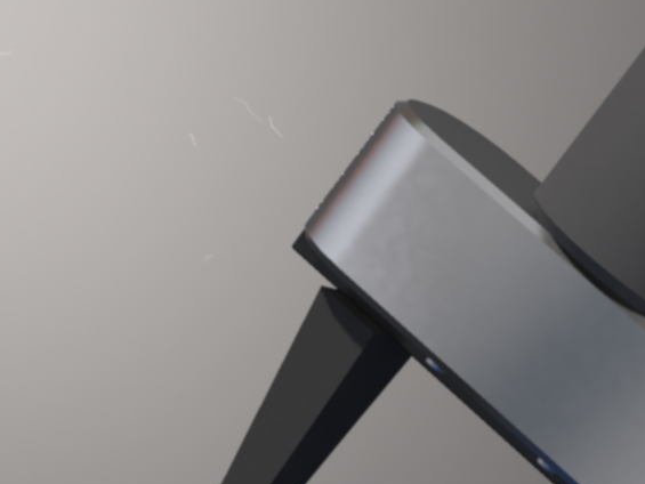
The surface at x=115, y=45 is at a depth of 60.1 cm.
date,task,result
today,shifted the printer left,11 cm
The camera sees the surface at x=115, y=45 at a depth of 60.1 cm.
